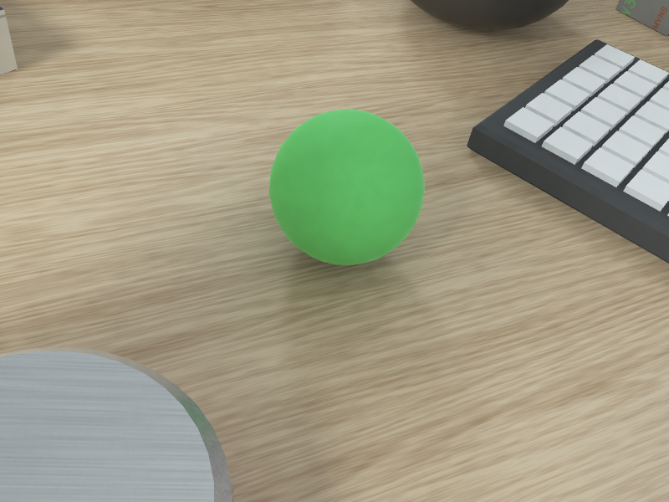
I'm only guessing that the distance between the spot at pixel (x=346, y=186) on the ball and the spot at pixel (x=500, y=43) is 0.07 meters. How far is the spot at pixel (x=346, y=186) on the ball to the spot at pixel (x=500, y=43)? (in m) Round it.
Roughly 0.22 meters.
